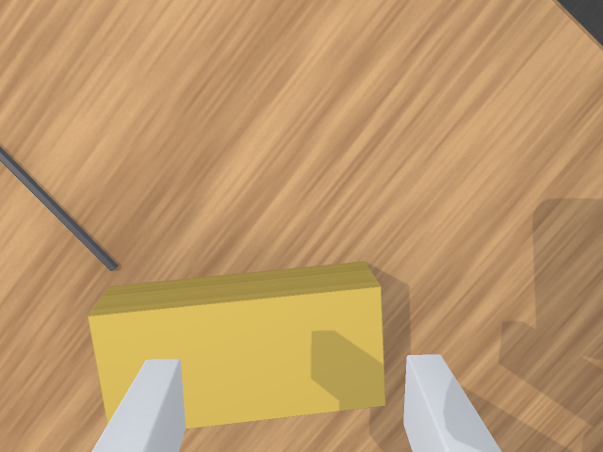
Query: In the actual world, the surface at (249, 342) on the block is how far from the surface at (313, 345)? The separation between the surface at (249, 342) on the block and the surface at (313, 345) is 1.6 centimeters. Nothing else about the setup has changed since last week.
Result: 1.6 centimeters
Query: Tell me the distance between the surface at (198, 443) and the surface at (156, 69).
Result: around 10.9 centimeters
